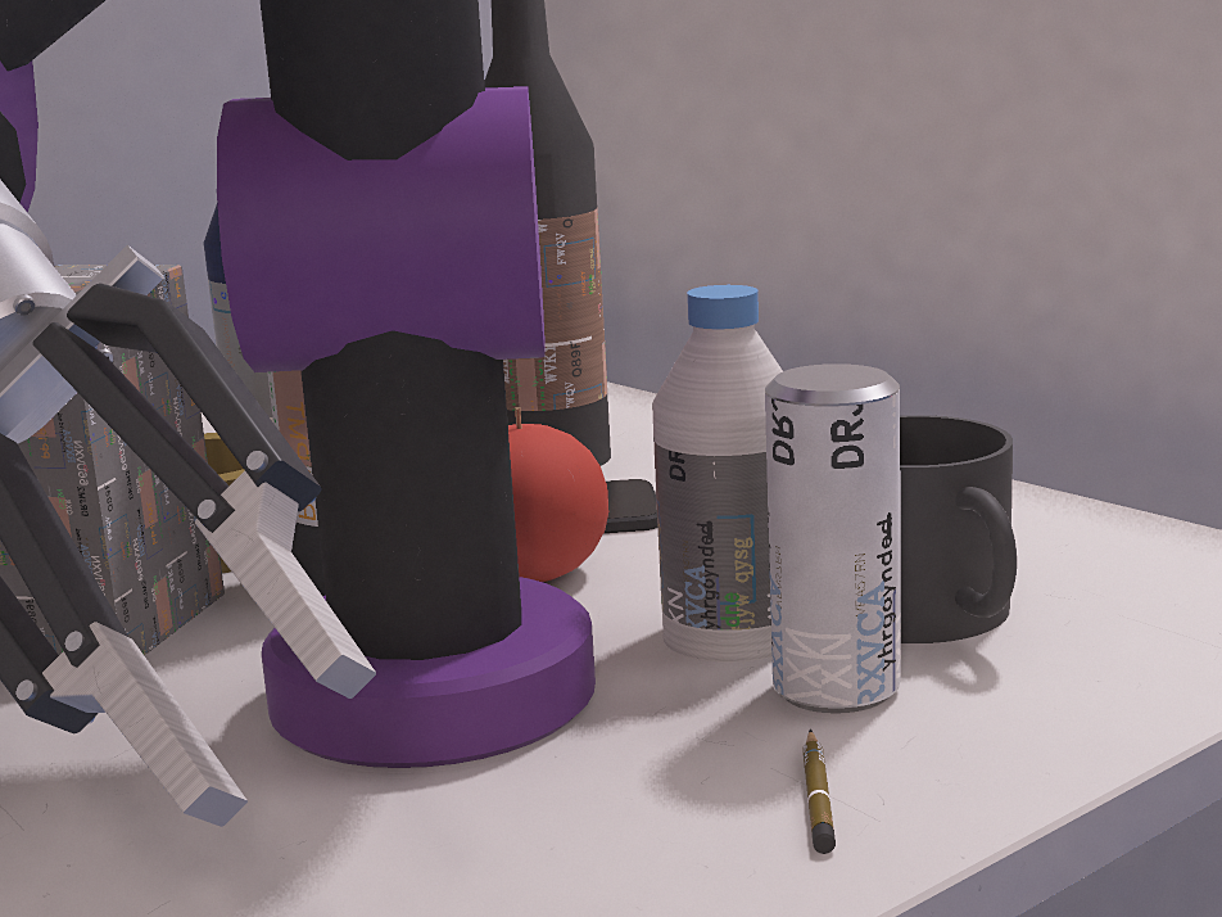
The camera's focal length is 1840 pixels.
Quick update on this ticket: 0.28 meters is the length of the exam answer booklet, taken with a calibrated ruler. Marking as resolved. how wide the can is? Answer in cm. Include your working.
Depth ≈ 72.9 cm
Endpoints: (768, 538), (898, 537)
Size in the image = √((898 - 768)² + (538 - 537)²) = 130 px
Actual size = depth · size in the image / focal length = 72.9 · 130 / 1840 = 5.2 cm
